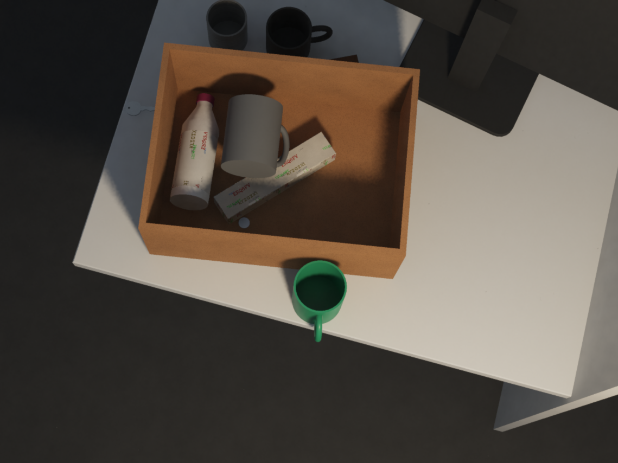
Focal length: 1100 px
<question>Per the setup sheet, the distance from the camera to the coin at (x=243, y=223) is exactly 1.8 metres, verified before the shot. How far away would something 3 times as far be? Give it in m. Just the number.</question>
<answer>5.4</answer>
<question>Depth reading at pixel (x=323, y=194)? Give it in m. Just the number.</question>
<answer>1.8</answer>
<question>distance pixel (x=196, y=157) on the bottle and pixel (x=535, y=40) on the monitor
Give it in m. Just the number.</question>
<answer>0.6</answer>
